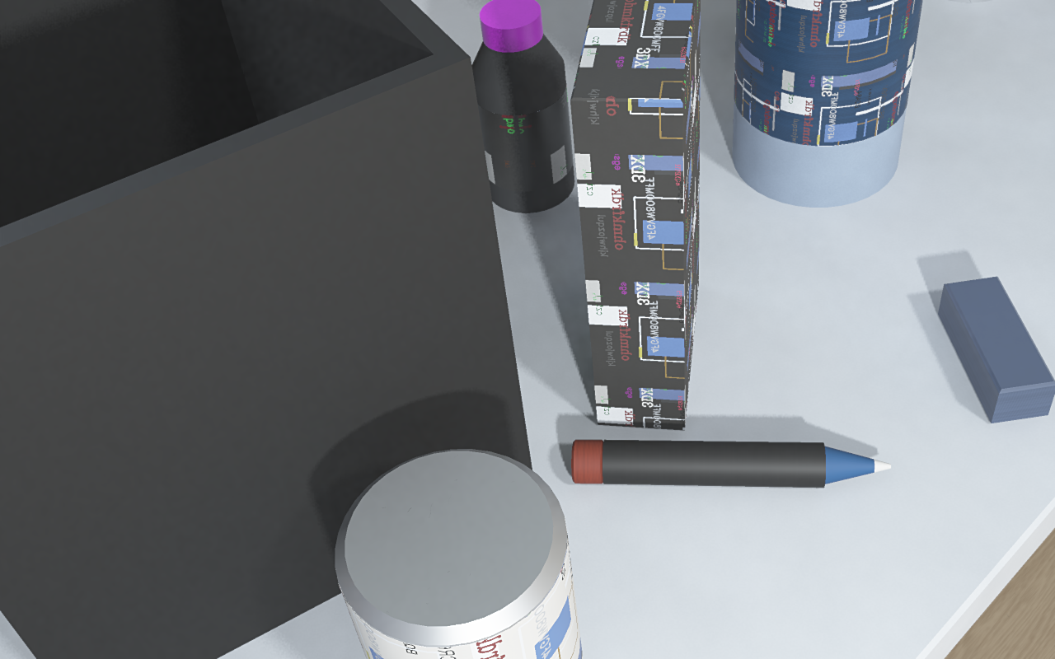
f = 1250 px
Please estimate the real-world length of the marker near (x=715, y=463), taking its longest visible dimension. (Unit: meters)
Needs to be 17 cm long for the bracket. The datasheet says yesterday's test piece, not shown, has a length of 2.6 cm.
0.132 m.
